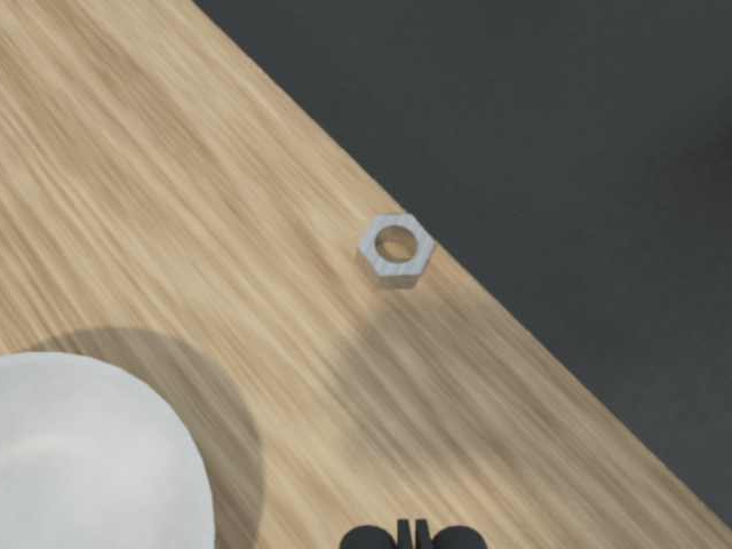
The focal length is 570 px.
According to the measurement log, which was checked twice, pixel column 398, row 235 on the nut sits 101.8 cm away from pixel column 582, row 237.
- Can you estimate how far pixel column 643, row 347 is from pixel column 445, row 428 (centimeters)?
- It comes to 98.4 cm.
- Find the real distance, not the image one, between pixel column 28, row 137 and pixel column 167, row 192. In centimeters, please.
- It comes to 5.4 cm.
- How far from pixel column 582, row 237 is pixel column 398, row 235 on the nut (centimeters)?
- 101.8 cm
